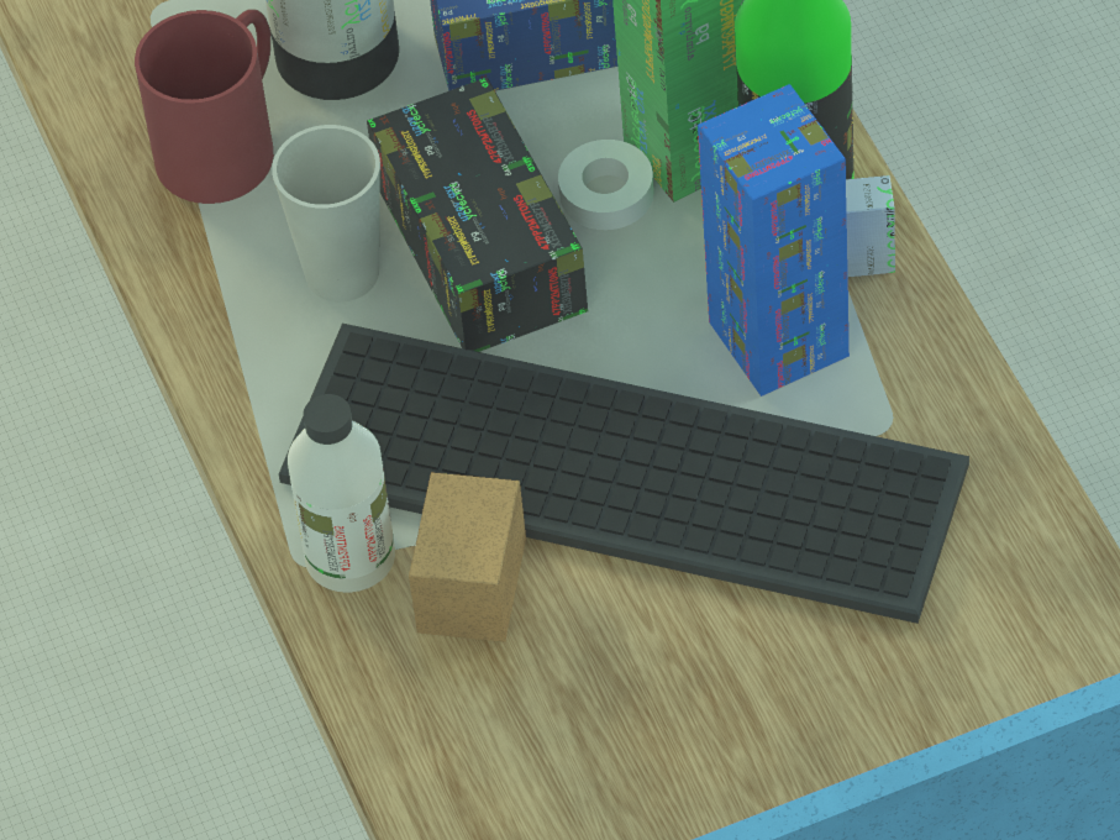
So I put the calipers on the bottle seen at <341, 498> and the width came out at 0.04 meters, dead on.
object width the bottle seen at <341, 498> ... 0.04 meters
